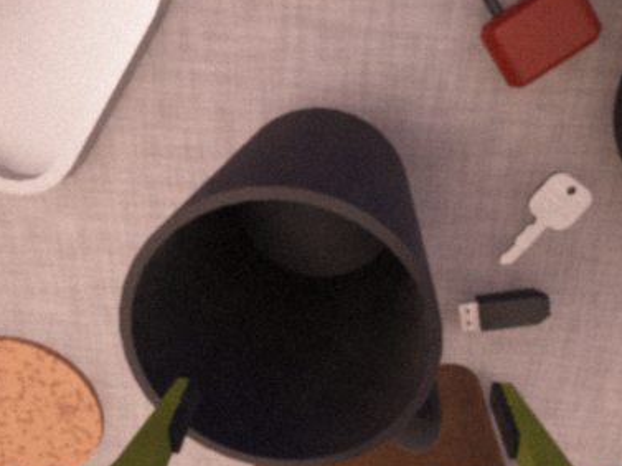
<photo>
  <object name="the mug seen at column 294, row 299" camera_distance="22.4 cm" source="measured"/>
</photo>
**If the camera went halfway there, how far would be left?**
11.2 cm.

